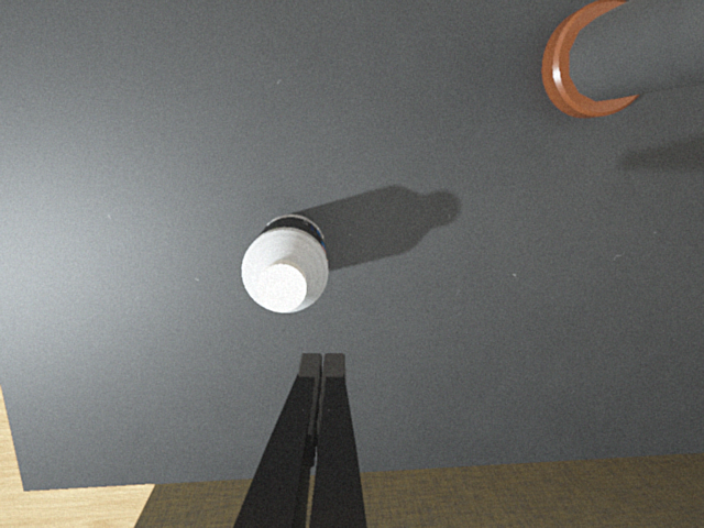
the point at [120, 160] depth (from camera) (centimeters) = 34
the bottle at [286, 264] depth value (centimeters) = 25
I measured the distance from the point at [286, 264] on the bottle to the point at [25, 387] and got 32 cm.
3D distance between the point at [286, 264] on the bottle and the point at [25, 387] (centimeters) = 32
